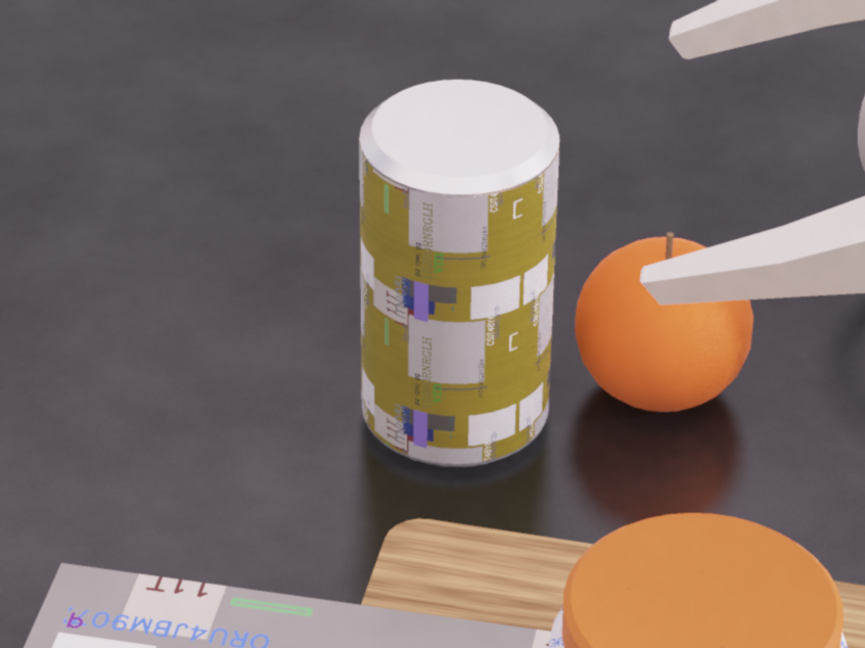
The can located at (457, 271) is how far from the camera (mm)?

964

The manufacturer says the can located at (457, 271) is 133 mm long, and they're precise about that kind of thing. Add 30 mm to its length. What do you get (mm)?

163

